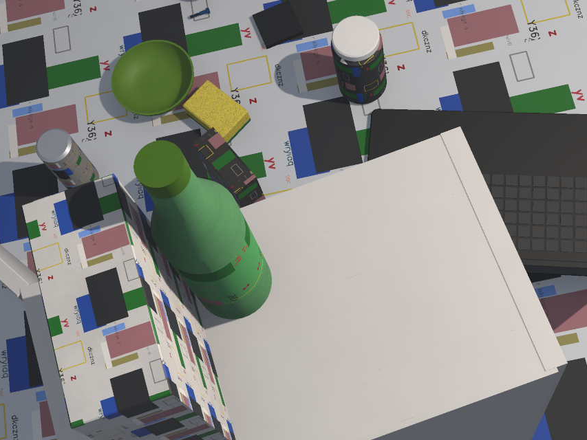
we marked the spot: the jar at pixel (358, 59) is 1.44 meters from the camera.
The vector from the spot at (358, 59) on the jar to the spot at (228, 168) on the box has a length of 0.25 meters.
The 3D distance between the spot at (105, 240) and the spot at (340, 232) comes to 0.25 meters.
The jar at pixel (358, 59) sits 1.44 meters from the camera.
